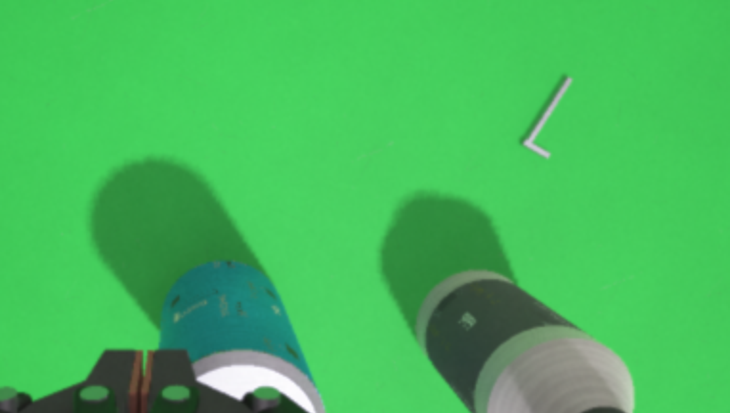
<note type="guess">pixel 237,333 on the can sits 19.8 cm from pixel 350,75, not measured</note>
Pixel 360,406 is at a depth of 39.4 cm.
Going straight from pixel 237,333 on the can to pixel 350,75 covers 15.3 cm.
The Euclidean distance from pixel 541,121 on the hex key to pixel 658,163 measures 7 cm.
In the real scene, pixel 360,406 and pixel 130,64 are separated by 22.6 cm, point to point.
